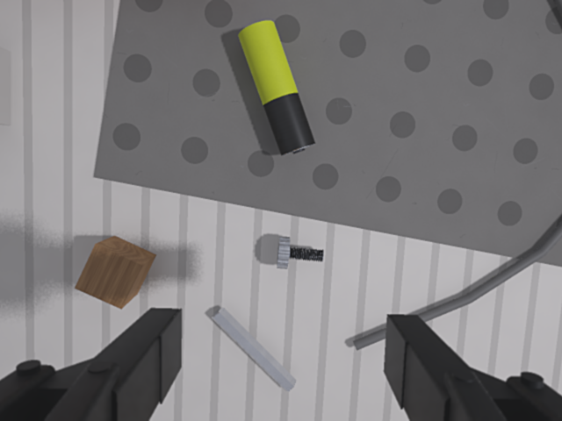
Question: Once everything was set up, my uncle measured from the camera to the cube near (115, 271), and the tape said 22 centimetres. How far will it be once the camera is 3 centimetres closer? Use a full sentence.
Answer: It works out to 19 centimetres.

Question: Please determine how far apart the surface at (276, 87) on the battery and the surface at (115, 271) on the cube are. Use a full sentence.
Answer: Going straight from the surface at (276, 87) on the battery to the surface at (115, 271) on the cube covers 13.1 centimetres.

